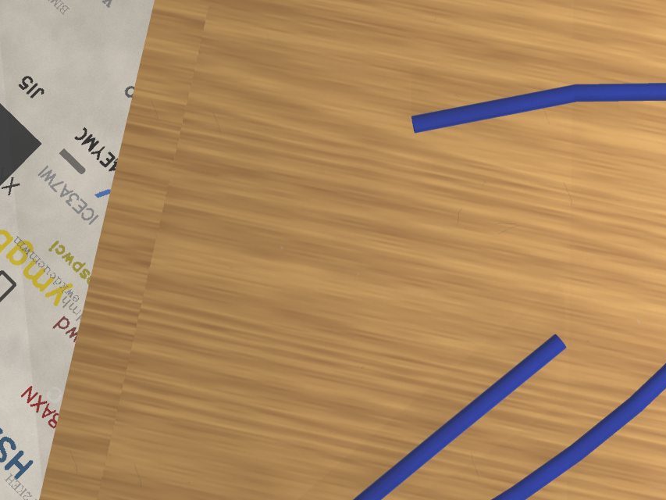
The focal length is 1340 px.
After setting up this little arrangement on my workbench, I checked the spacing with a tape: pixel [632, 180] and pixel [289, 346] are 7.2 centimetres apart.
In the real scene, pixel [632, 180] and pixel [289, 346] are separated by 7.2 centimetres, point to point.
